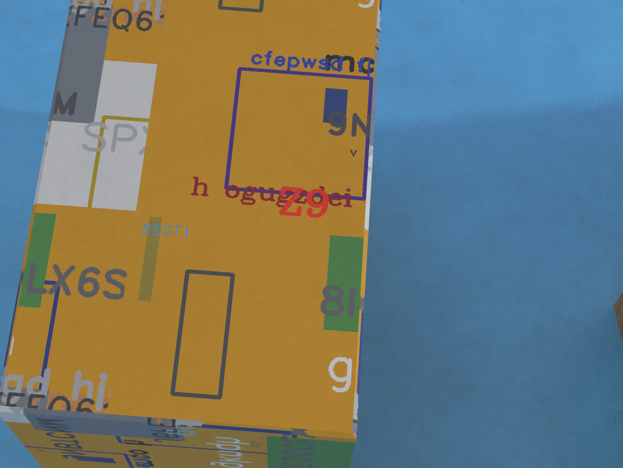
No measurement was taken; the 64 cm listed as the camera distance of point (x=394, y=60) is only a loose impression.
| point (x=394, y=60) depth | 47 cm |
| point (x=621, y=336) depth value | 43 cm |
